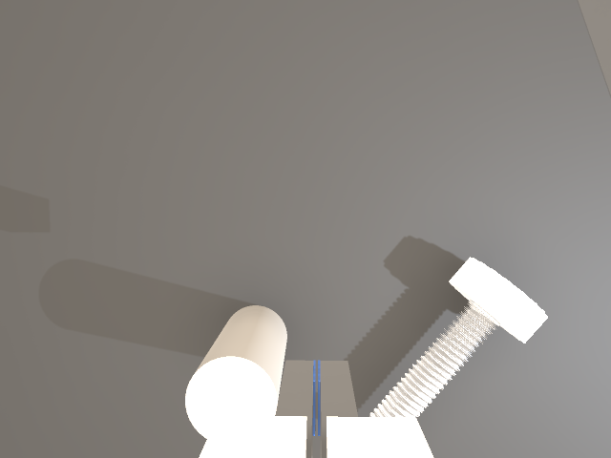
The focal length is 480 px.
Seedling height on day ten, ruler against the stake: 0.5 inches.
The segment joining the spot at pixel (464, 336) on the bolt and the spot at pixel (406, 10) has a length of 7 inches.
